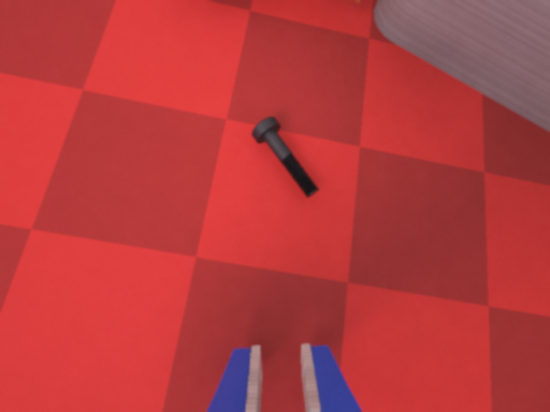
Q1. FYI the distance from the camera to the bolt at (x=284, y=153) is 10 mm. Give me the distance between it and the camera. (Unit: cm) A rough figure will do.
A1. Roughly 10 centimetres. The 10 mm figure must have the wrong number or unit.

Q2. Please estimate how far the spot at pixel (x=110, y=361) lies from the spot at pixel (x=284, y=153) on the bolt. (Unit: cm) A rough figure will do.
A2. 8 centimetres

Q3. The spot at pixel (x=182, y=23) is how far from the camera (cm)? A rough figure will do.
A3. 12 centimetres

